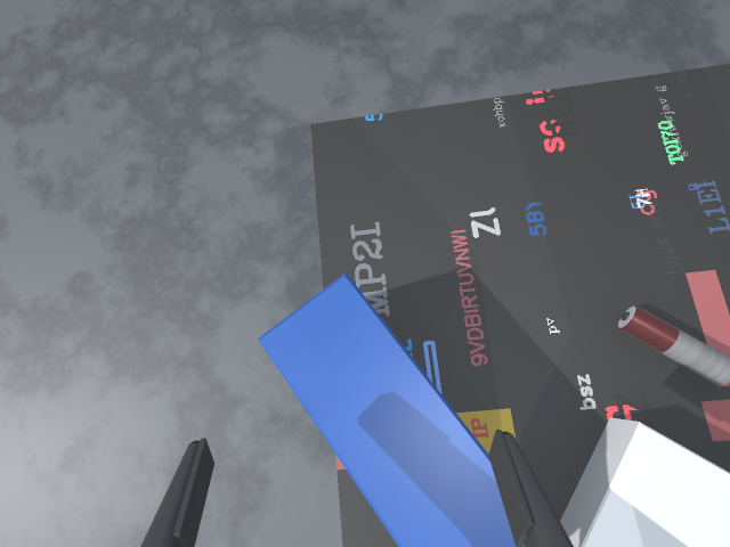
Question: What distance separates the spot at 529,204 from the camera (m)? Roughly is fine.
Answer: Relative to the camera, the spot at 529,204 sits at a depth of 0.25 m.

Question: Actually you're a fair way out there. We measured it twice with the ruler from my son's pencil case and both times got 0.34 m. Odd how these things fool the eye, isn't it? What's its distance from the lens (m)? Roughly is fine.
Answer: The distance between the lens and the spot at 529,204 is 0.34 m.

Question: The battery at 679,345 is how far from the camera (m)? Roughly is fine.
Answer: The distance between the lens and the battery at 679,345 is 0.29 m.

